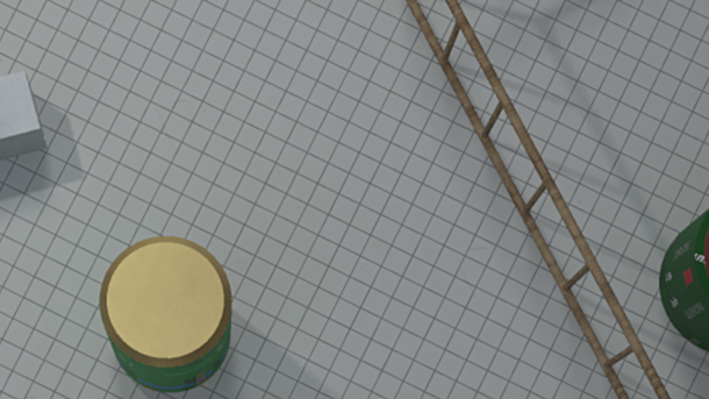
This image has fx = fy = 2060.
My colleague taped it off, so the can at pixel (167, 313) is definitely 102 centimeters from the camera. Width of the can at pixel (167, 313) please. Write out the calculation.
Distance from the camera = 102.0 cm (given)
Endpoints: (101, 314), (230, 314)
Size in the image = 230 - 101 = 129 px
Actual size = distance from the camera * size in the image / focal length = 102.0 * 129 / 2060 = 6.4 cm
